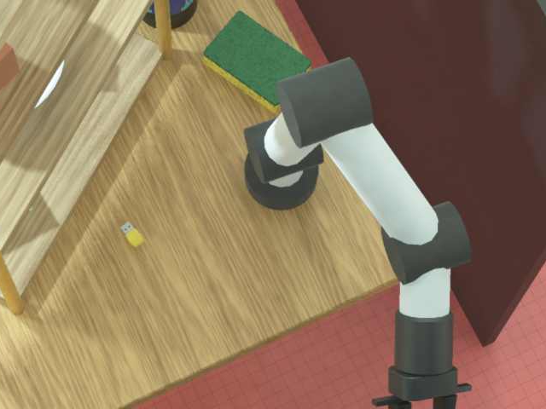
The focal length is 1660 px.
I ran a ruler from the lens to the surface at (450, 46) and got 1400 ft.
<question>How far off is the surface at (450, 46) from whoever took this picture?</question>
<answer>1400 ft can't be right. It looks like about 6.9 ft.</answer>
